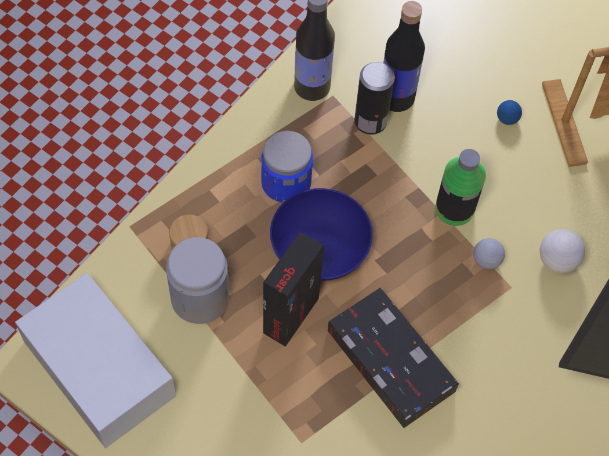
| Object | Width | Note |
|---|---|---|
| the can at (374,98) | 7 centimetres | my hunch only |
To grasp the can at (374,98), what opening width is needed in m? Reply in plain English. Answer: It's about 0.05 m across.
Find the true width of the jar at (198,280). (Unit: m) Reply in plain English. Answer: 0.08 m or so.
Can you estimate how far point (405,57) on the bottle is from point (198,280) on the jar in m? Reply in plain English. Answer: Roughly 0.48 m in a straight line.
